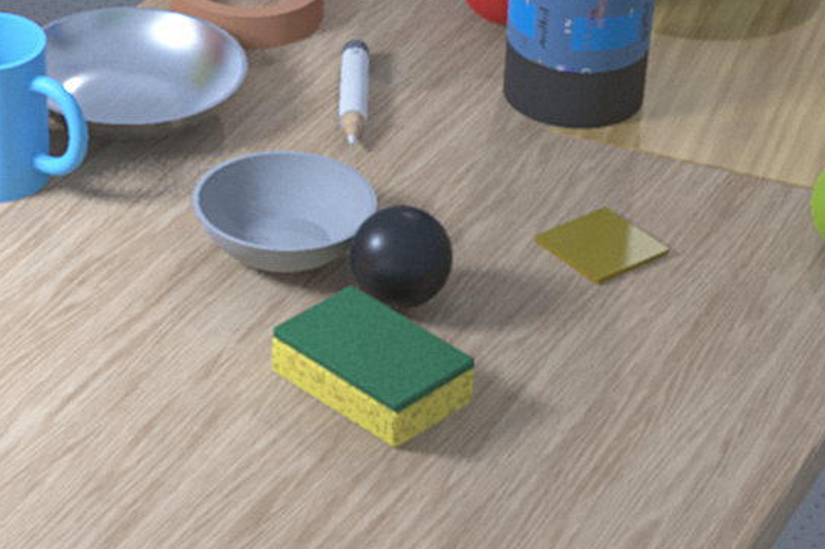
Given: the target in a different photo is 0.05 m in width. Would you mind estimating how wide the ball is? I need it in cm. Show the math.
Distance ~ 143.1 cm
Edges: (349, 256), (452, 256)
Size in the image = 452 - 349 = 103 px
Focal length ~ 2650 px
Physical size = distance * size in the image / focal length = 143.1 * 103 / 2650 = 5.6 cm
